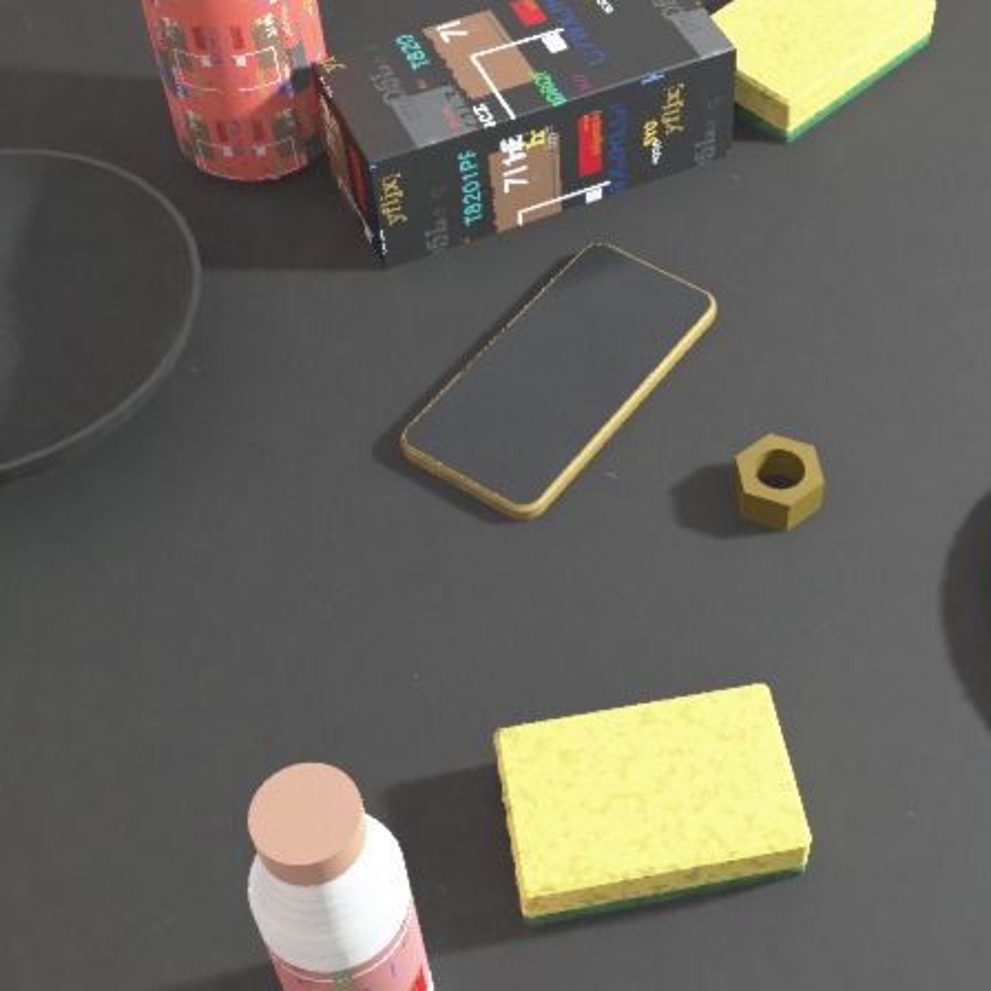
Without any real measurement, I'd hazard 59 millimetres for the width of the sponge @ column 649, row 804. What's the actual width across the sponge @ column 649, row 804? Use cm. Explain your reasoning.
Distance ≈ 58.6 cm
Edge pixels: (636, 707), (670, 898)
Apparent size = √((670 − 636)² + (898 − 707)²) = 194 px
Focal length ≈ 1710 px
Real size = distance × apparent size / focal length = 58.6 × 194 / 1710 = 6.6 cm
